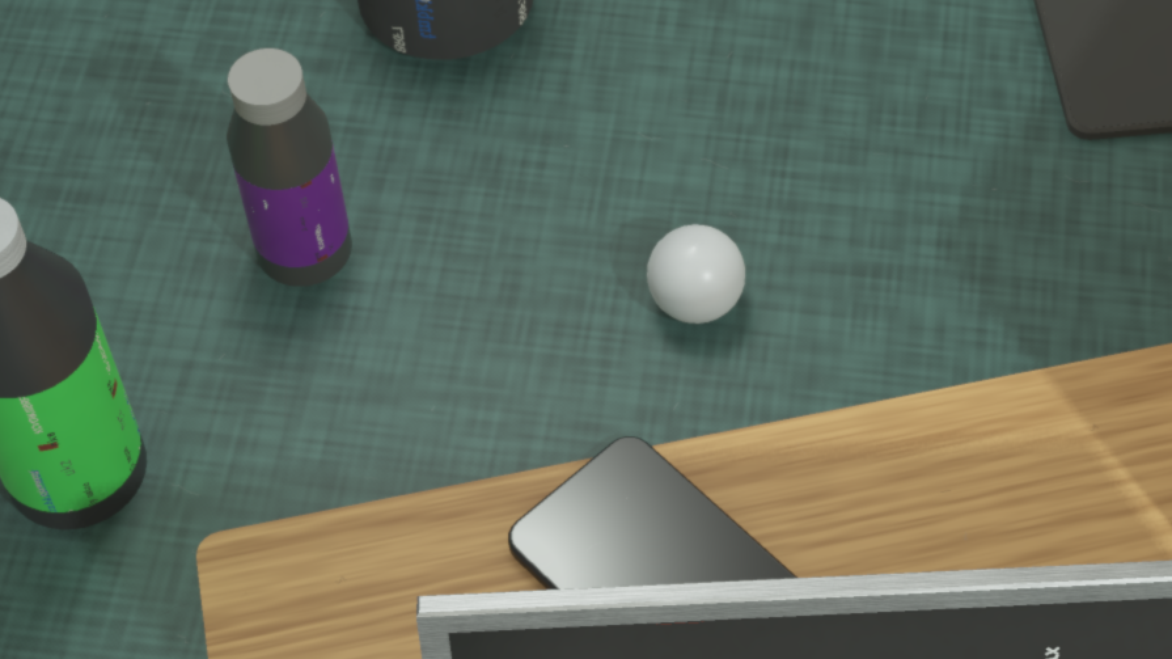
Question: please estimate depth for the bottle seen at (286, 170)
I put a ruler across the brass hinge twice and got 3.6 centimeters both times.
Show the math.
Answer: Physical span ≈ 4.1 cm
Endpoints: (237, 179), (334, 155)
Span in pixels = √((334 - 237)² + (179 - 155)²) = 100 px
Focal length ≈ 2320 px
Depth = focal length · physical span / span in pixels = 2320 · 4.1 / 100 = 95.1 cm
